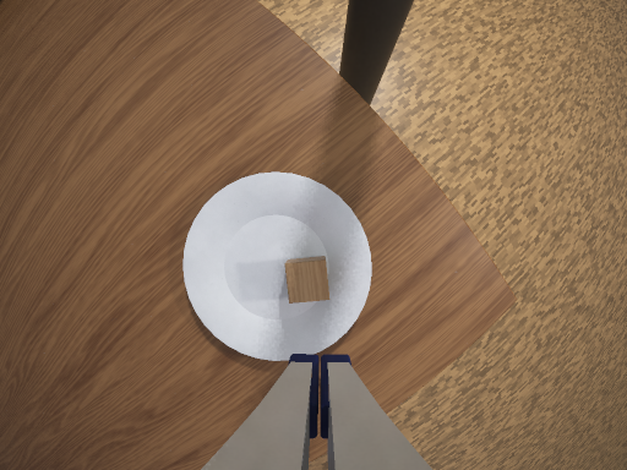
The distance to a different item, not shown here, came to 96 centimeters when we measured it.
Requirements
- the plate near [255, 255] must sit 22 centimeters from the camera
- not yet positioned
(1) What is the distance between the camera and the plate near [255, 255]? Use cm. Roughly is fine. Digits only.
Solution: 30
